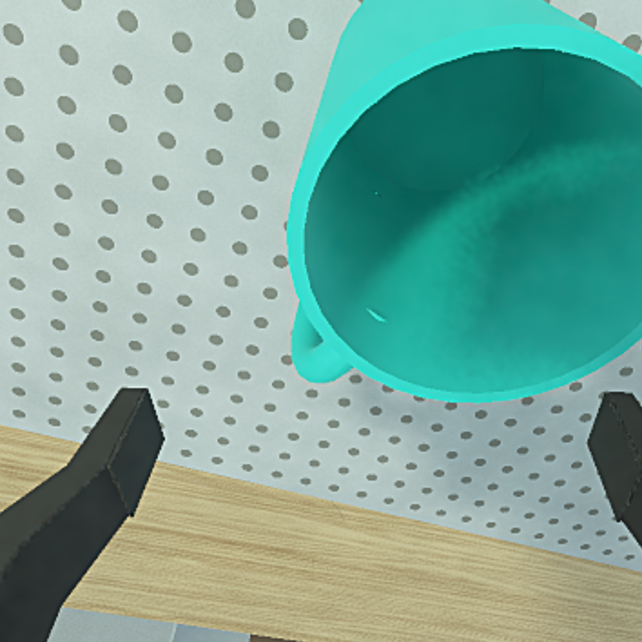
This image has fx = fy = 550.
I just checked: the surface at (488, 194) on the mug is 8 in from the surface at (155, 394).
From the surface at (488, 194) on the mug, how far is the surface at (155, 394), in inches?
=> 8
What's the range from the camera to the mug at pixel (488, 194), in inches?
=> 8
